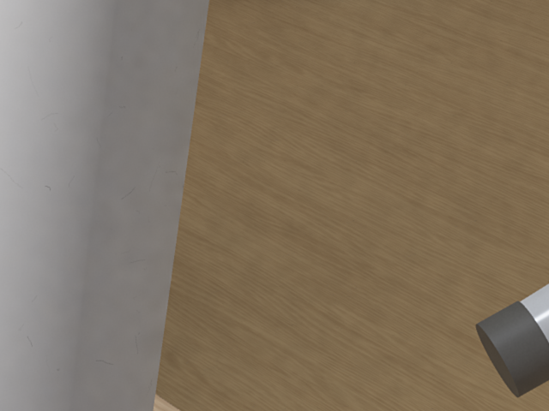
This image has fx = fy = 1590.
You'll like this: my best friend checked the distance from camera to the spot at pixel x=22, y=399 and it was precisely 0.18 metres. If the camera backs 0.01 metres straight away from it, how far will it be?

0.19 metres

